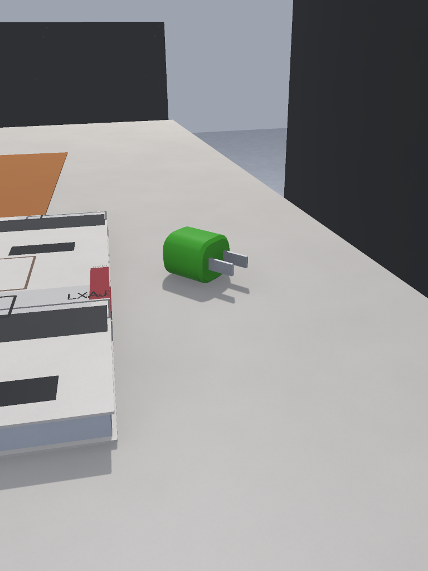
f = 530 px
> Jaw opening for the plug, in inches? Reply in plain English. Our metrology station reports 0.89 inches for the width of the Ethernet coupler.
The plug has a width of 1 inch.
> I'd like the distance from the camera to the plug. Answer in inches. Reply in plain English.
The plug sits 10.4 inches from the camera.
